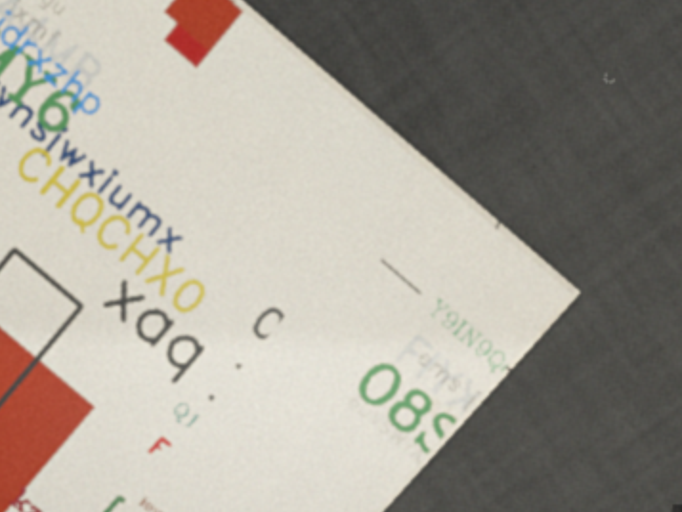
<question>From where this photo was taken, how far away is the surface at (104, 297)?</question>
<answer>It's about 0.075 m away.</answer>
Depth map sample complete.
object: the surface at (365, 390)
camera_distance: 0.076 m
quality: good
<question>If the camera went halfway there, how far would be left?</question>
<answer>That would be 0.038 m.</answer>
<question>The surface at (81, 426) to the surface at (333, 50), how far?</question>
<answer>It comes to 0.1 m.</answer>
